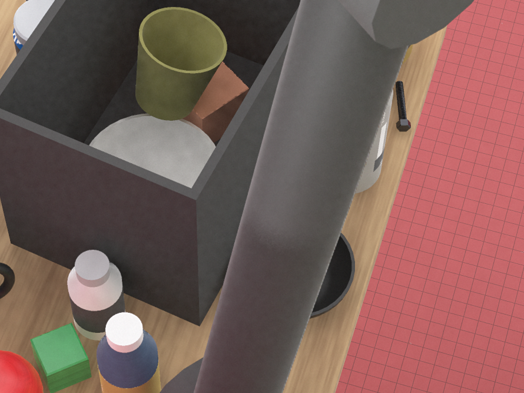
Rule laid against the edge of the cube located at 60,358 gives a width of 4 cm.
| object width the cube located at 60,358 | 4 cm |
